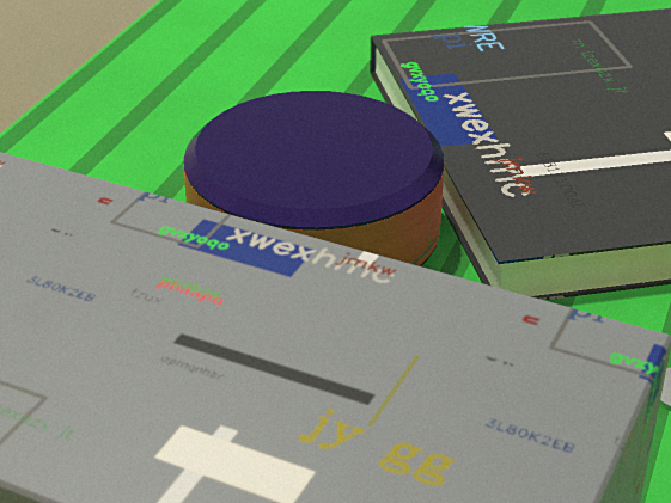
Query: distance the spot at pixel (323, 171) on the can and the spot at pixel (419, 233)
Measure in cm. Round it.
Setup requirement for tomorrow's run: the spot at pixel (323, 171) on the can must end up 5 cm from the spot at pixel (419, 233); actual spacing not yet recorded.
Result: That's roughly 4 cm.
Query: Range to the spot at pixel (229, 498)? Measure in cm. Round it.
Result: 22 cm from the camera.
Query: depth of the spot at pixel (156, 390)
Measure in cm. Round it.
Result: The camera is 24 cm from the spot at pixel (156, 390).
